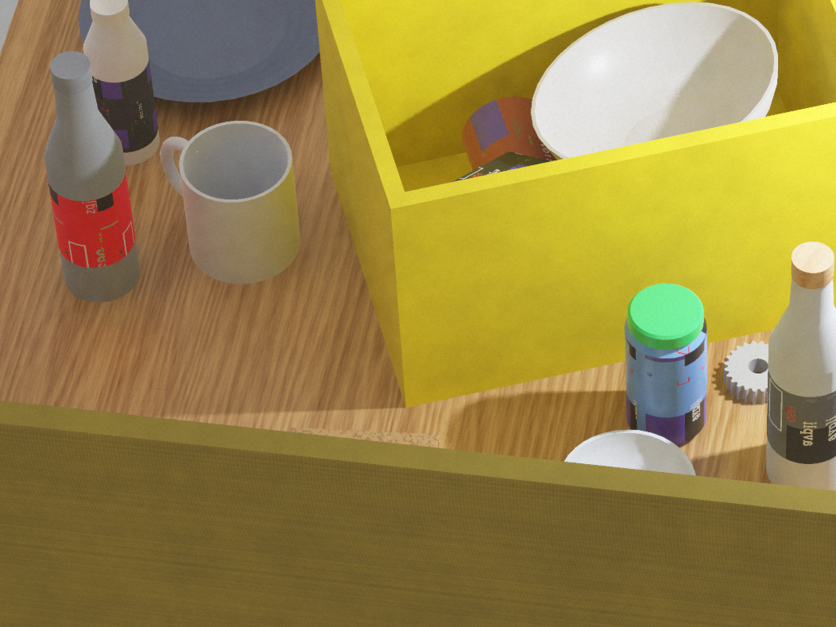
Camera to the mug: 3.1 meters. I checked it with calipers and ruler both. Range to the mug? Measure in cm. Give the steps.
Distance = 310.0 cm (as stated)
Answer: 310.0 cm
